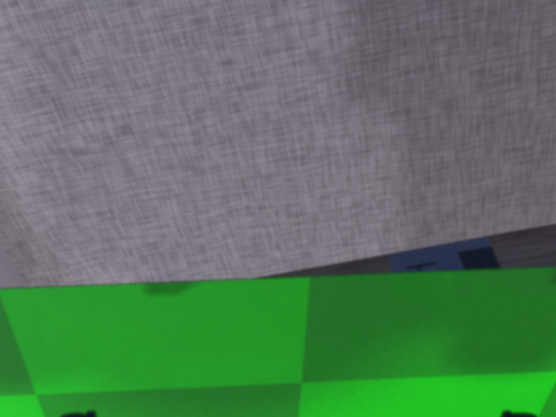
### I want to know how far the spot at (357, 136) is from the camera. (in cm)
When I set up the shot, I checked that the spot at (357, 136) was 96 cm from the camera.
Using the given value, 96cm.

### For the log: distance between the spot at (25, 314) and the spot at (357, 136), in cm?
I get 84.9cm.

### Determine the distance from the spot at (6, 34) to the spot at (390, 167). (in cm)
Straight line: 53.3cm.

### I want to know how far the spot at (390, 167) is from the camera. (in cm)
100.1cm from the camera.

